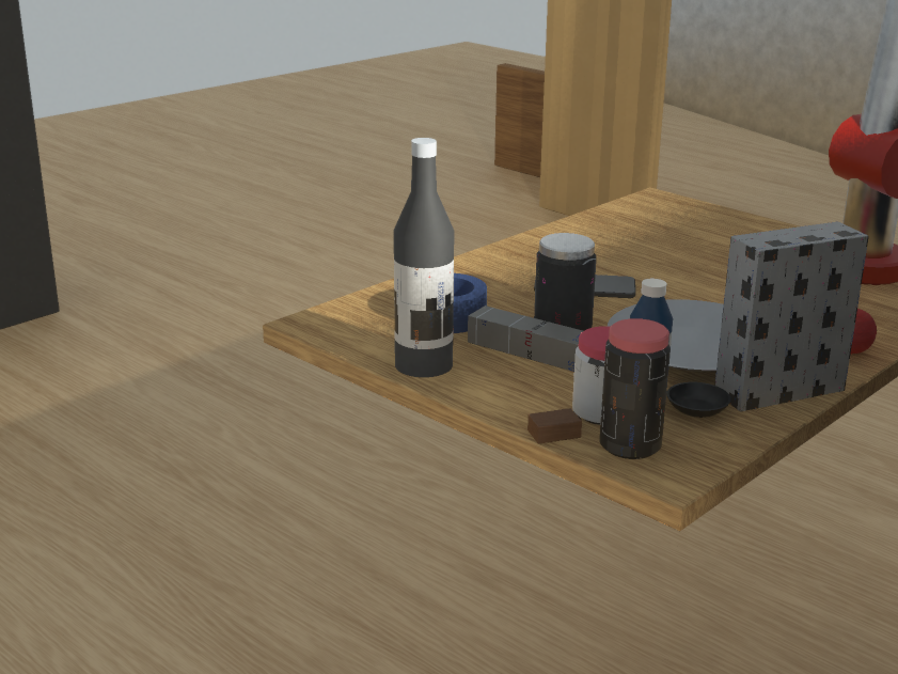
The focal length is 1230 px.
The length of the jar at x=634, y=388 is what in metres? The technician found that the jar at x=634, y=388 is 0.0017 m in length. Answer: 0.0017 m can't be right. It looks like about 0.16 m.
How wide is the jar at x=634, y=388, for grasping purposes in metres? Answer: ~0.07 m
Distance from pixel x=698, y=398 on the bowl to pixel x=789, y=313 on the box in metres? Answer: ~0.15 m
